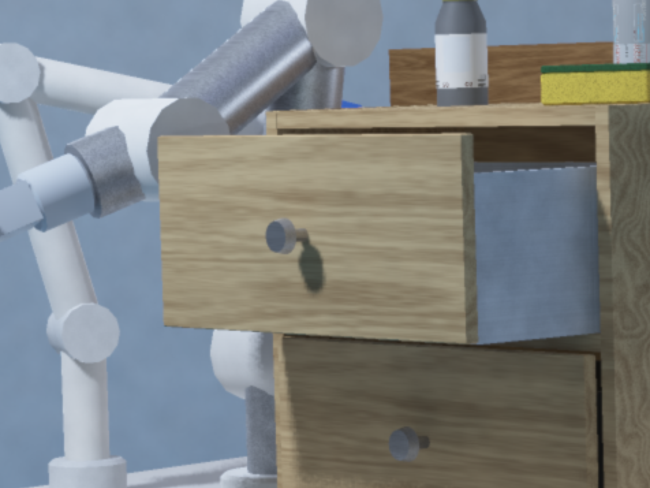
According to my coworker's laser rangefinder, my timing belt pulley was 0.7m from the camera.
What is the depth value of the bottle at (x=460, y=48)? Around 2.93m
